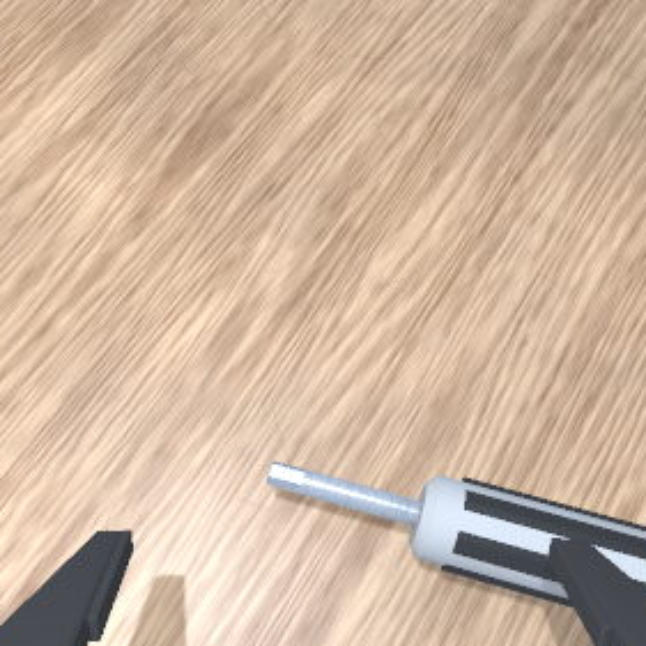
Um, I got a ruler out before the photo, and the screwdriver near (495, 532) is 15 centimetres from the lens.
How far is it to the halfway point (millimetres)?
75 mm

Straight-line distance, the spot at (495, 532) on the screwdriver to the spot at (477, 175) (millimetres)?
about 115 mm

